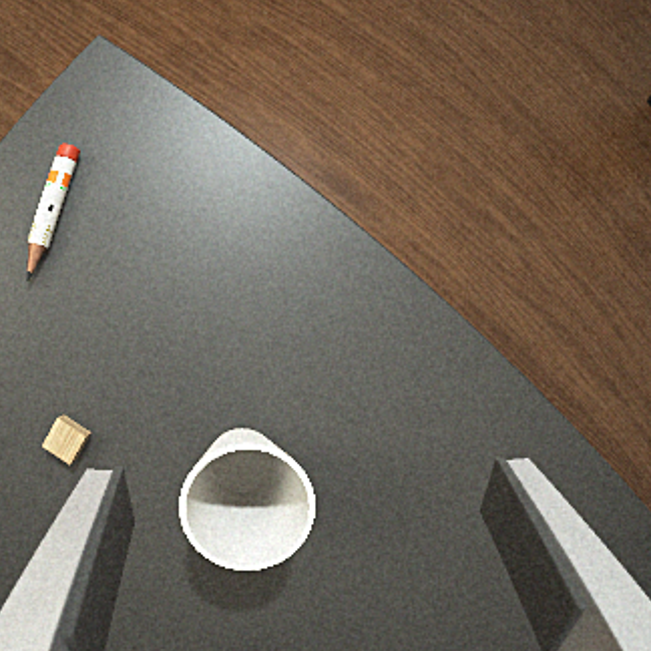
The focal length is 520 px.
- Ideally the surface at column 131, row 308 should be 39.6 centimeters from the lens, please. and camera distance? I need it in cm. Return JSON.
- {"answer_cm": 32.9}
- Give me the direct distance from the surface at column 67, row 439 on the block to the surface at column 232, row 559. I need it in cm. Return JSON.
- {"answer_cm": 14.3}
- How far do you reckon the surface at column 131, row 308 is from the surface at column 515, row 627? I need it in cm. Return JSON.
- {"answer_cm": 40.4}
